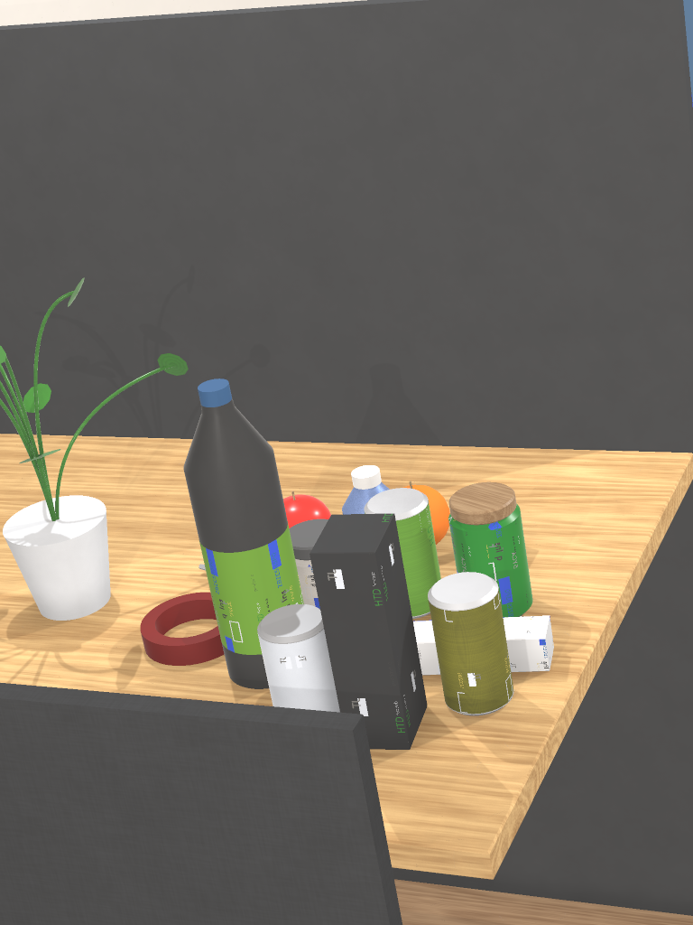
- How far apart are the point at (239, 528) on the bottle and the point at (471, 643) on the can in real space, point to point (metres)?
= 0.25
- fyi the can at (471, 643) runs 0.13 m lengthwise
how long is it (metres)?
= 0.13
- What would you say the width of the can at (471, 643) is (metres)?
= 0.06
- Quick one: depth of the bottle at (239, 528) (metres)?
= 1.84
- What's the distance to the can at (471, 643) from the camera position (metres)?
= 1.77
